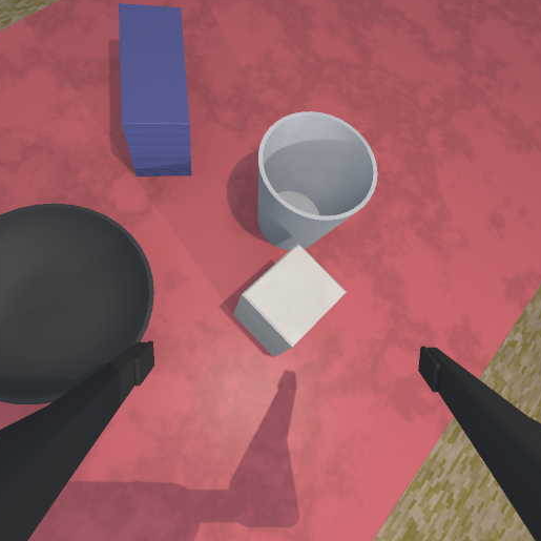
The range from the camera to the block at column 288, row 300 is 26 cm.
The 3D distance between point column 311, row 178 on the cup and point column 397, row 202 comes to 10 cm.
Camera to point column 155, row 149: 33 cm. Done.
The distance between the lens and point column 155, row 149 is 33 cm.
